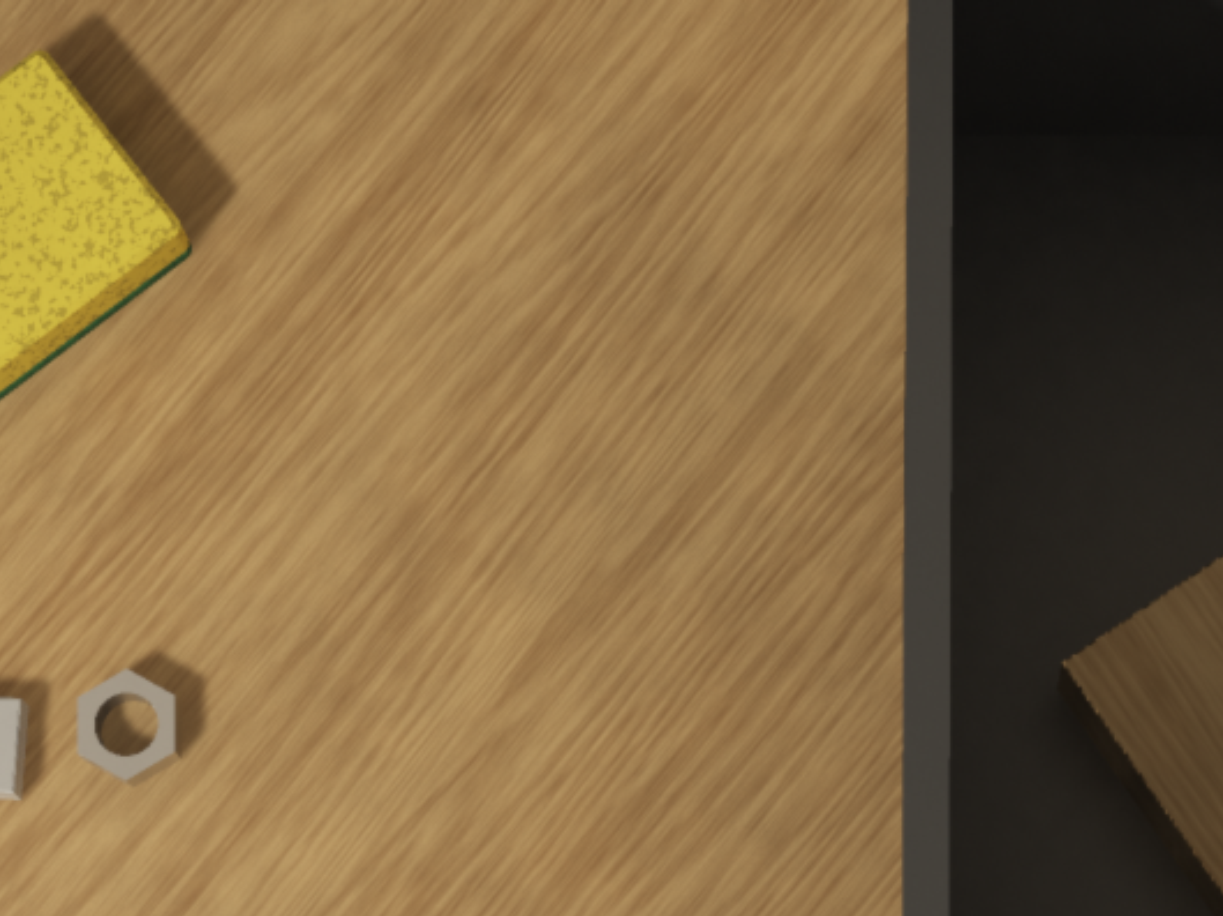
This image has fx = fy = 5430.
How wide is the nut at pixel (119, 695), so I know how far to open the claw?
Just about 0.03m.
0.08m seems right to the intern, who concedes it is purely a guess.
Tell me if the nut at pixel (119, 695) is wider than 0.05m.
no
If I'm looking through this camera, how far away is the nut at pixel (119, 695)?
Its depth is about 1.42m.
